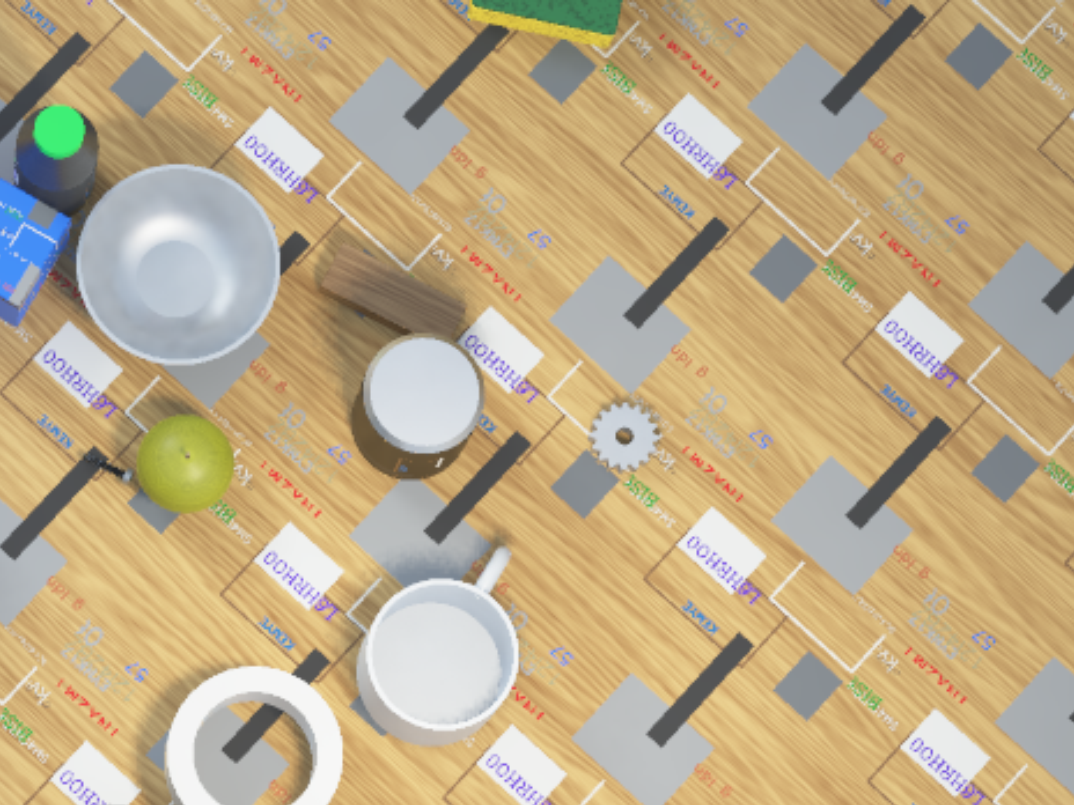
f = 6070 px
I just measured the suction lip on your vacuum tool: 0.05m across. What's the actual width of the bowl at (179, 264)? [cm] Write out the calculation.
Distance from the camera ≈ 374.2 cm
Opposite edges: (77, 264), (278, 264)
Size in pixels = 278 − 77 = 201 px
Real size = distance from the camera × size in pixels / focal length = 374.2 × 201 / 6070 = 12.4 cm
